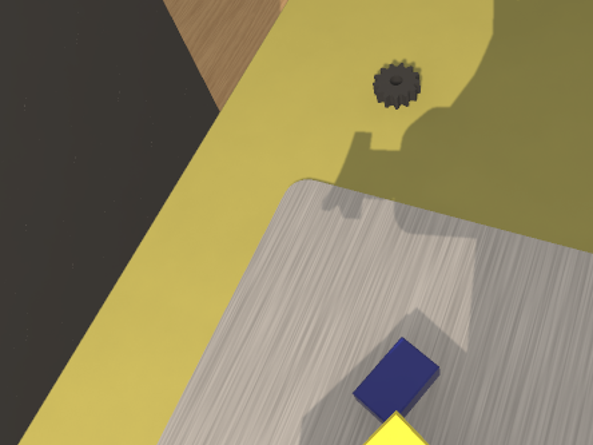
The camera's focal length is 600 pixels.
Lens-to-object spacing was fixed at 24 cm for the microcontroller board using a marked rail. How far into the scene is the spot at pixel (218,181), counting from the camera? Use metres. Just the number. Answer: 0.417
